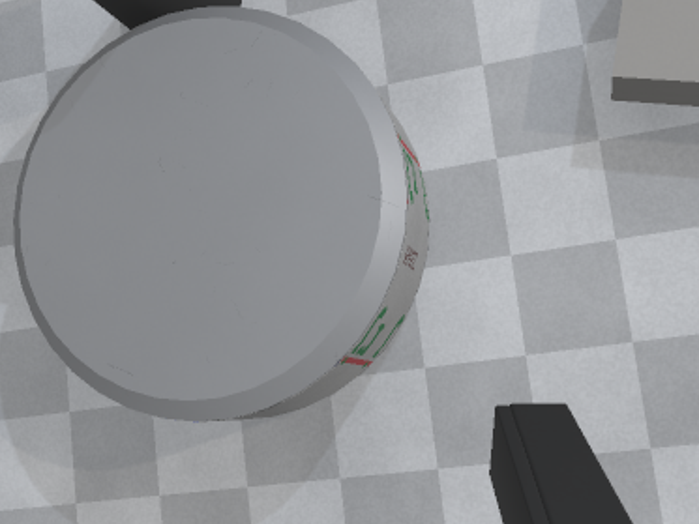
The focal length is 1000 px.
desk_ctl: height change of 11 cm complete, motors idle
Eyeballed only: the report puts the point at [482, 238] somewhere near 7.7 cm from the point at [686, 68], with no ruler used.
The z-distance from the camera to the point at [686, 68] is 19.6 cm.
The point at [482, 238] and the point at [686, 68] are 5.3 cm apart.
